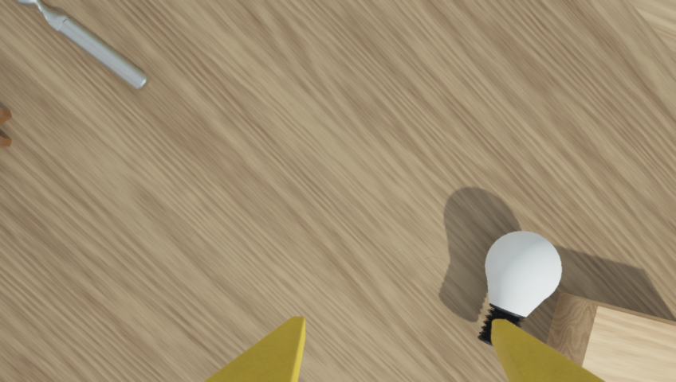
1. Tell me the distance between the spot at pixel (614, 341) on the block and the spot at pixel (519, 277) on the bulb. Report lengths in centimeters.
~5.1 centimetres
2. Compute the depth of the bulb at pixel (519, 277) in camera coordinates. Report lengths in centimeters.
I'd estimate 25.8 centimetres.
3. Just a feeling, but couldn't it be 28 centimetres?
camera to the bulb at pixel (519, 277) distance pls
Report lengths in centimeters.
It's about 25.8 centimetres away.
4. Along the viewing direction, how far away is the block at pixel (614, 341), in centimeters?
Looks like 26.3 centimetres.
